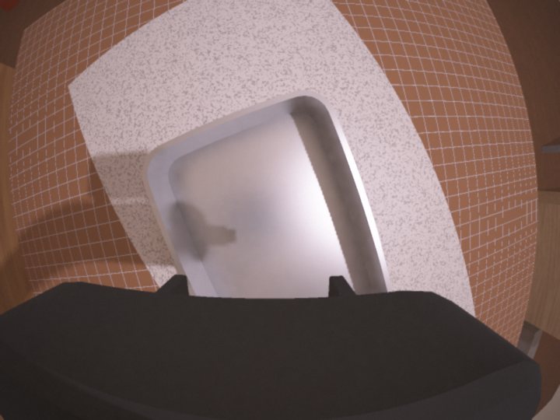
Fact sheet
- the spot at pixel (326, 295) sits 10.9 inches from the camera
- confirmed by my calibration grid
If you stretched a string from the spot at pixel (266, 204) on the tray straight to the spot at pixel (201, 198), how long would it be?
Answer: 2.7 inches
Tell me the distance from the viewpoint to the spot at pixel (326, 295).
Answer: 10.9 inches
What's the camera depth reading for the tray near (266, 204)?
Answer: 10.3 inches
